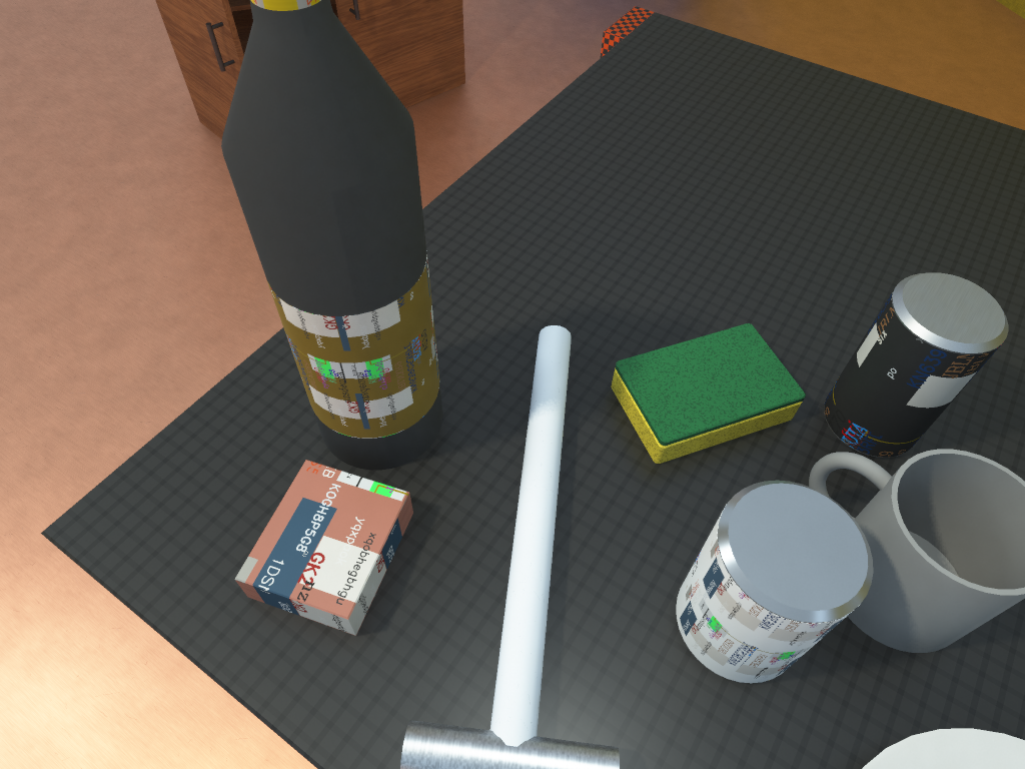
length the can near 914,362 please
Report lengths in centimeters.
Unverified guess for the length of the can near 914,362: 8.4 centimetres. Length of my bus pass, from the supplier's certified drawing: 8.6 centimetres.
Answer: 13
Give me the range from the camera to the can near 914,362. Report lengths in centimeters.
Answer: 42.8
